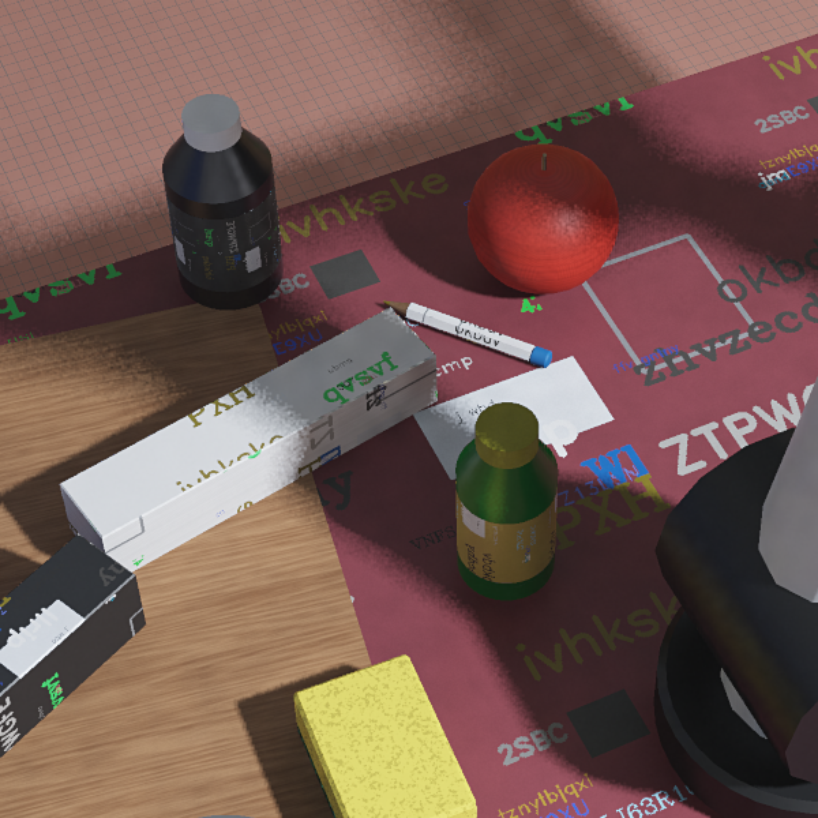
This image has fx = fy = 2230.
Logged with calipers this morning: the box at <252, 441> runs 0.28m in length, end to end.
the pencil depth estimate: 1.68m
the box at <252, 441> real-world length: 0.28m
